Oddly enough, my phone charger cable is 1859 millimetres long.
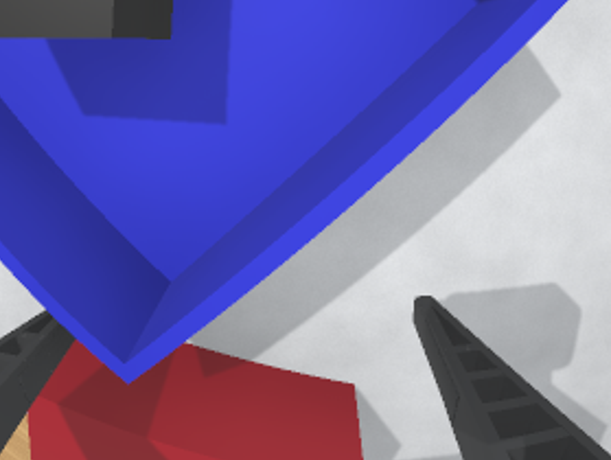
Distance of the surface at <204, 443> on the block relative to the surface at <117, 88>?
approx 110 millimetres

